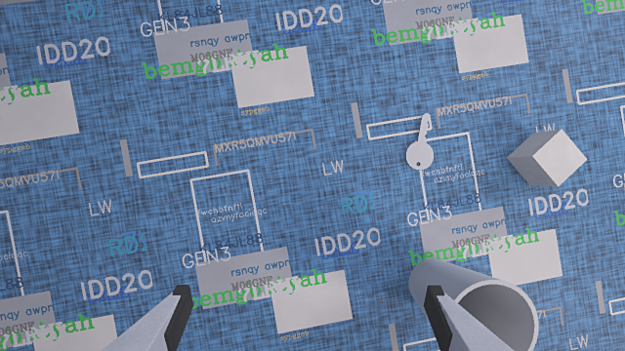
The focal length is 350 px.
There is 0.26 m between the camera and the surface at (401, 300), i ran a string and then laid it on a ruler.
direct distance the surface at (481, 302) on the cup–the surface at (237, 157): 0.19 m
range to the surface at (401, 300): 0.26 m
